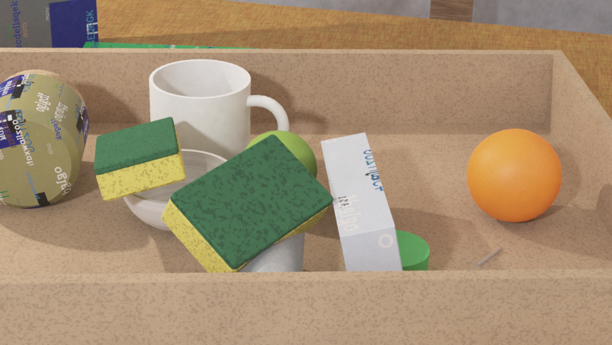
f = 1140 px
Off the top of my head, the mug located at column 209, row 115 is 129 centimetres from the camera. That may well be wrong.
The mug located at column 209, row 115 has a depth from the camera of 94.8 centimetres.
